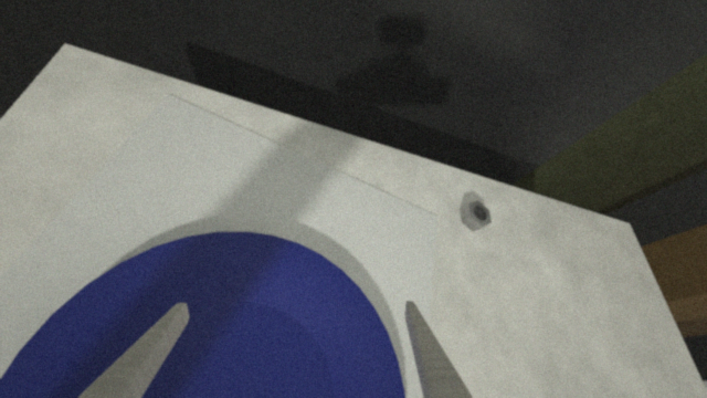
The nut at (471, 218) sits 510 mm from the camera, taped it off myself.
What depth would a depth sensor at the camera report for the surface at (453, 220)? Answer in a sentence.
The camera is 521 mm from the surface at (453, 220).

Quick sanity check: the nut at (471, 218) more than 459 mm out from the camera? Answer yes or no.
Yes.

